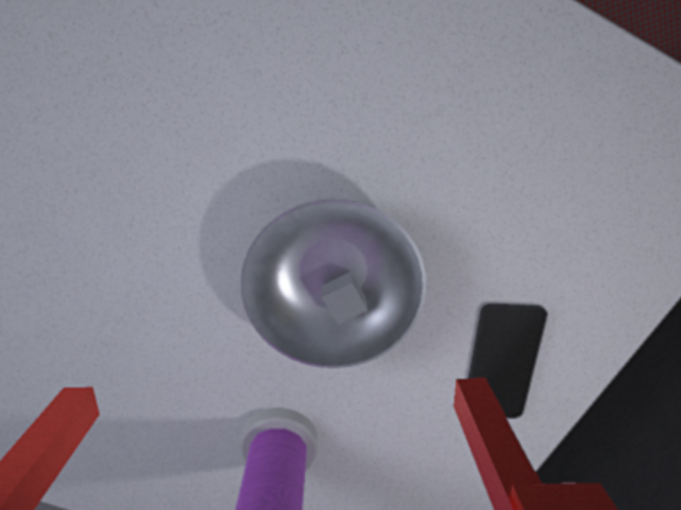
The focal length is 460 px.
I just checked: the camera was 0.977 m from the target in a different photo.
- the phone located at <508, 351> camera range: 0.495 m.
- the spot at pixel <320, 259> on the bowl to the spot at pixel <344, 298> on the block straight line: 0.048 m.
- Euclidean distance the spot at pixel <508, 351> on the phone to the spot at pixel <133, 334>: 0.404 m.
